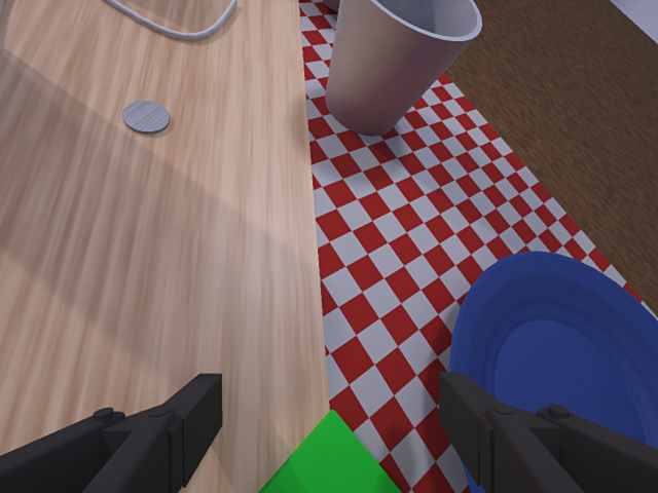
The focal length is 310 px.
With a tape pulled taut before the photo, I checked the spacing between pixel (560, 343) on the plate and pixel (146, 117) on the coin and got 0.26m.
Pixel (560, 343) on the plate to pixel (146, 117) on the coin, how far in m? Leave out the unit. 0.26
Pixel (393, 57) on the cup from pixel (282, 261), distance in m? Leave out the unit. 0.114
